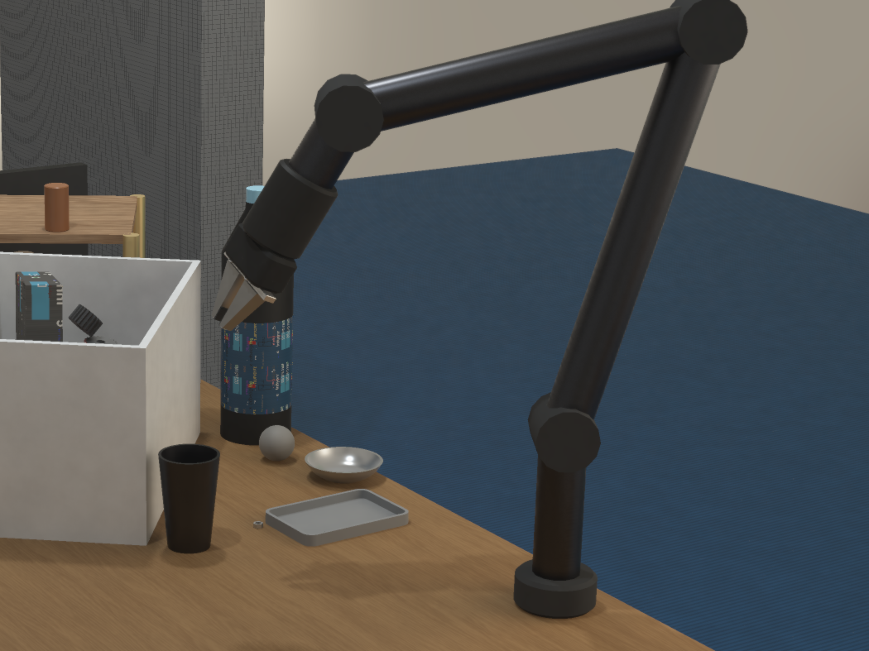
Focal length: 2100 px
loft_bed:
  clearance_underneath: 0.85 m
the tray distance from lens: 2.3 m
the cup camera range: 2.2 m
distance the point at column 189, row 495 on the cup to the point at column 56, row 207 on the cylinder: 0.6 m
